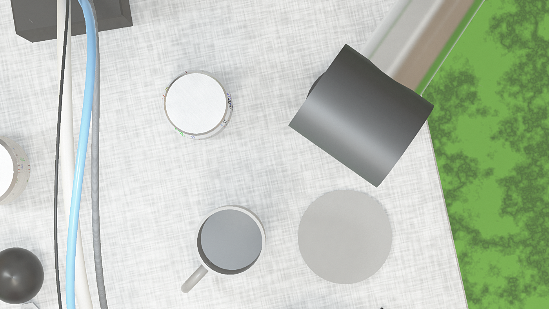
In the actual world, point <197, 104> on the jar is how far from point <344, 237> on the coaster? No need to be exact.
0.2 meters.
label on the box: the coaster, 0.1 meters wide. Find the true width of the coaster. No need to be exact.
0.1 meters.
